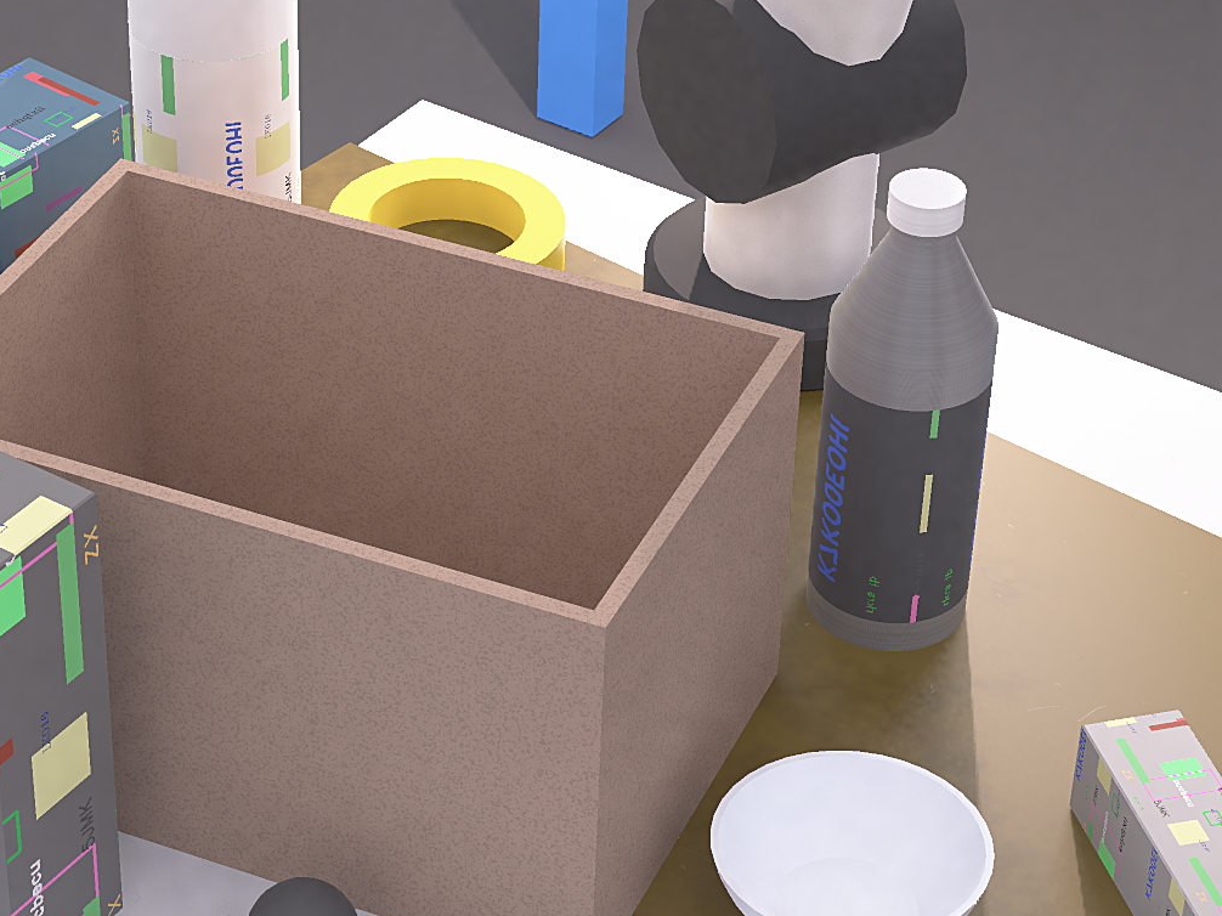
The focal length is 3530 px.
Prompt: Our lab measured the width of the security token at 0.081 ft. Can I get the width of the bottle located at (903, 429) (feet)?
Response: 0.2

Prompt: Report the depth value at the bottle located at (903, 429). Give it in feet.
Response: 4.6

